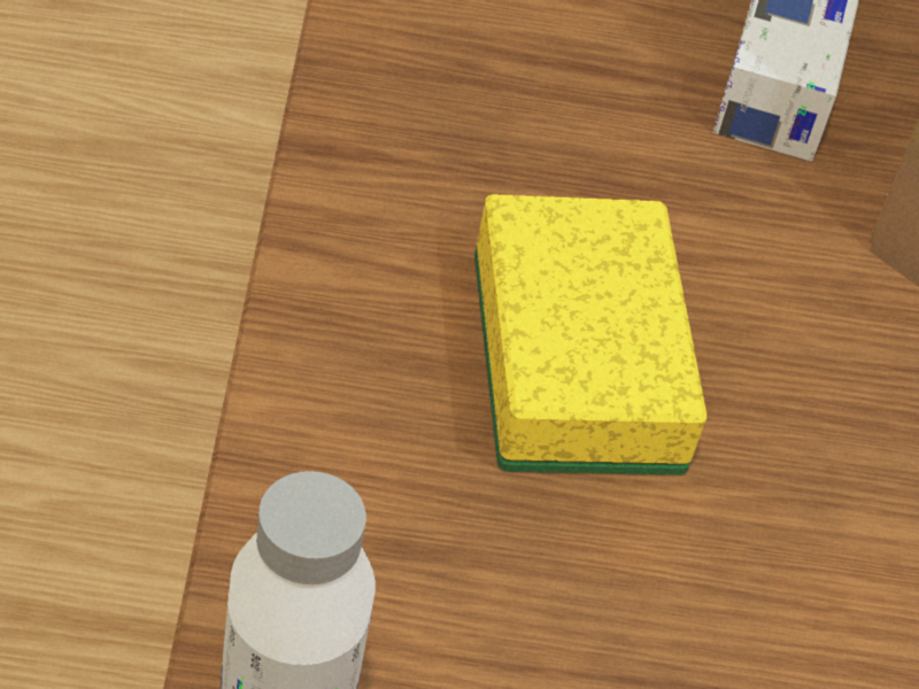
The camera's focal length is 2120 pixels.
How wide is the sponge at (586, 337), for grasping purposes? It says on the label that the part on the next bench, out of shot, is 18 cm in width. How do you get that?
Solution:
Distance from the camera ~ 77.0 cm
Opposite edges: (485, 346), (688, 323)
Size in the image = sqrt((688 - 485)**2 + (346 - 323)**2) = 204 px
Real size = distance from the camera * size in the image / focal length = 77.0 * 204 / 2120 = 7.4 cm
